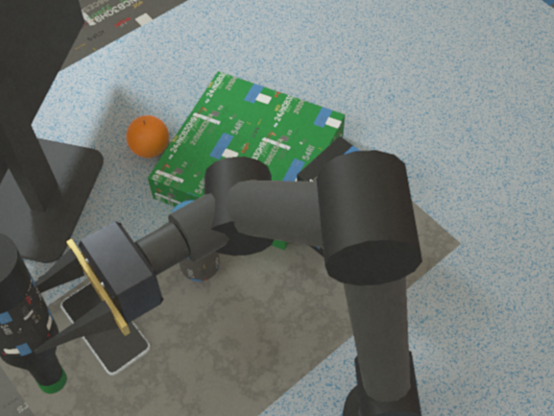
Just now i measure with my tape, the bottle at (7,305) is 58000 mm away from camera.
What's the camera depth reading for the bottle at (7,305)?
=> Roughly 656 mm. The 58000 mm figure must have the wrong number or unit.
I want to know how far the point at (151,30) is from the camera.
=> Somewhere near 1451 mm.
